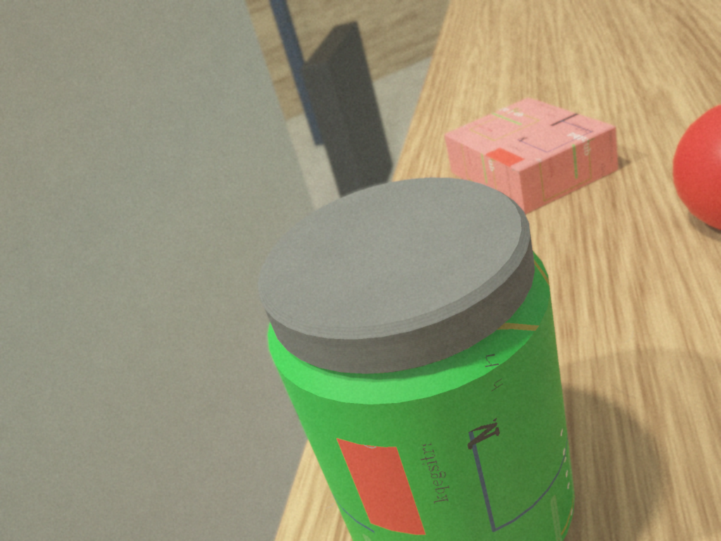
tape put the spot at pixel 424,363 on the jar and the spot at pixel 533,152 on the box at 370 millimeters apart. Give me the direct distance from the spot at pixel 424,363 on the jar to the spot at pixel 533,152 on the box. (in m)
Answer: The direct distance between the spot at pixel 424,363 on the jar and the spot at pixel 533,152 on the box works out to 0.37 m.
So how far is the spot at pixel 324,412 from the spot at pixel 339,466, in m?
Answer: The direct distance between the spot at pixel 324,412 and the spot at pixel 339,466 works out to 0.034 m.
